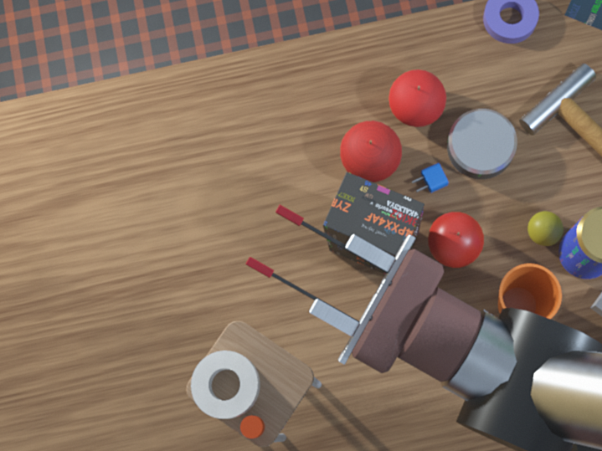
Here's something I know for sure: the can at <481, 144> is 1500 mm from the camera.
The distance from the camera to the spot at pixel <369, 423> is 1470 mm.
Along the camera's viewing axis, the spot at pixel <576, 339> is 1003 mm out.
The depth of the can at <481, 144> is 1500 mm.
